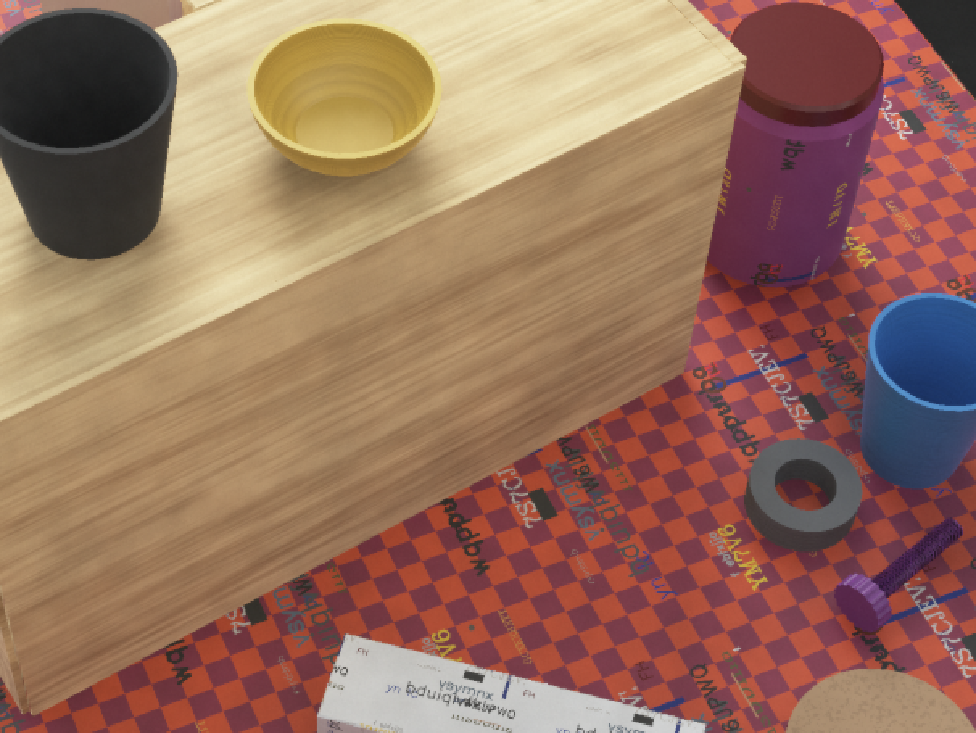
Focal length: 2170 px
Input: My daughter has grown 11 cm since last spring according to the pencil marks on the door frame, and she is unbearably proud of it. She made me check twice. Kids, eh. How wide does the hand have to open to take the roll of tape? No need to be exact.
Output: 6 cm.
